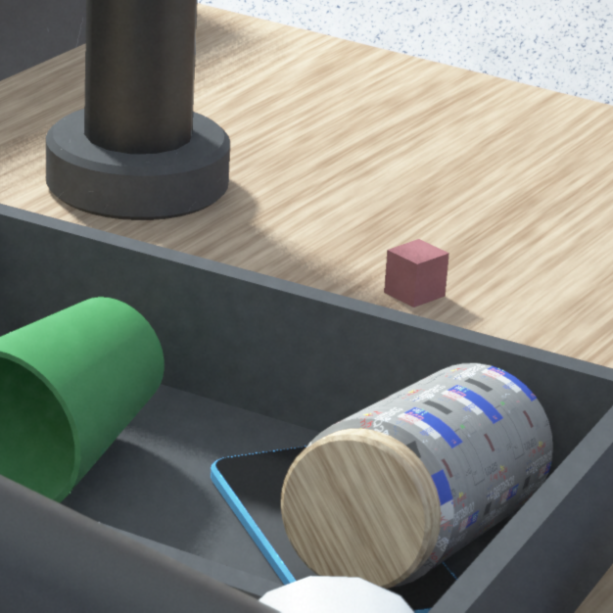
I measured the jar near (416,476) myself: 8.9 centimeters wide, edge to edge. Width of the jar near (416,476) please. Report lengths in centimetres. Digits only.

8.9

